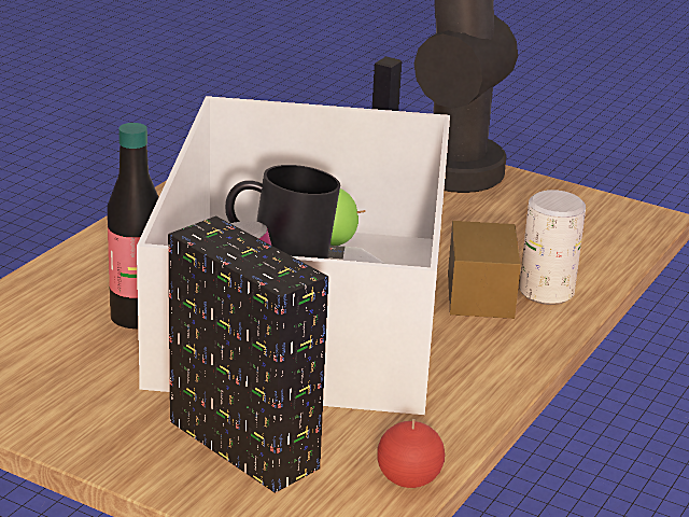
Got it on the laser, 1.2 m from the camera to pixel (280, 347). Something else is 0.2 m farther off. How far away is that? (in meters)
1.4 m

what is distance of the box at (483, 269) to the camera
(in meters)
1.51 m

